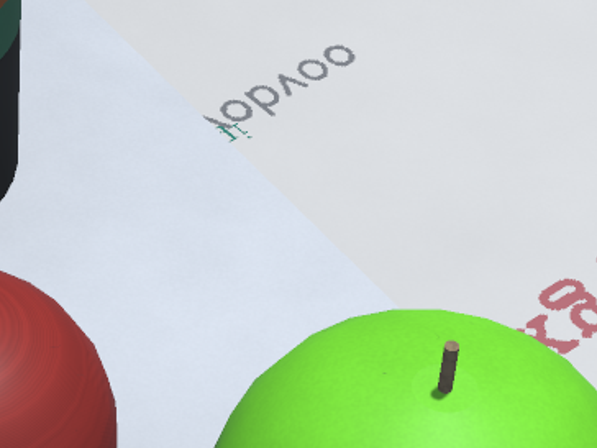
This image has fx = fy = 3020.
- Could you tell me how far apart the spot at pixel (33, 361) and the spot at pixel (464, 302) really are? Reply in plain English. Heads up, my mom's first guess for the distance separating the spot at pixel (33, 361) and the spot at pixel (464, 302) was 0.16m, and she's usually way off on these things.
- It's about 0.126m.
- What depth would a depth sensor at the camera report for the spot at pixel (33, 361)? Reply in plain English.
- 0.524m.
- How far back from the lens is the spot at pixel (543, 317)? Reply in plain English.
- About 0.62m from the camera.
